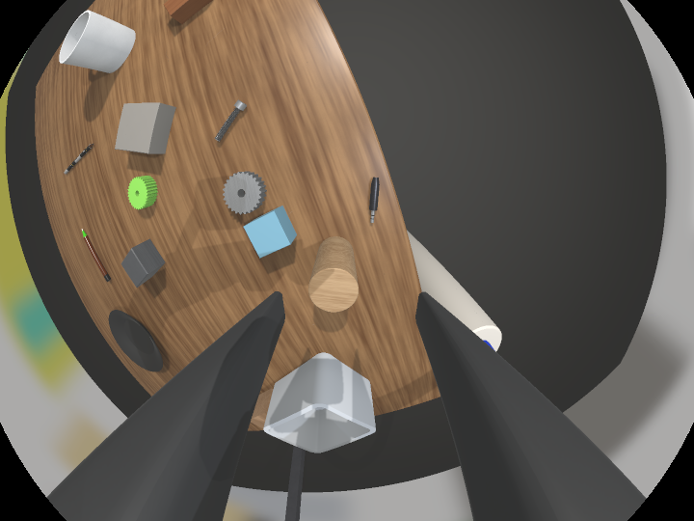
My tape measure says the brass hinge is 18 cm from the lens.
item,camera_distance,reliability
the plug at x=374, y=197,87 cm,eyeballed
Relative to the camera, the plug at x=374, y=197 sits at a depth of 23.7 cm.
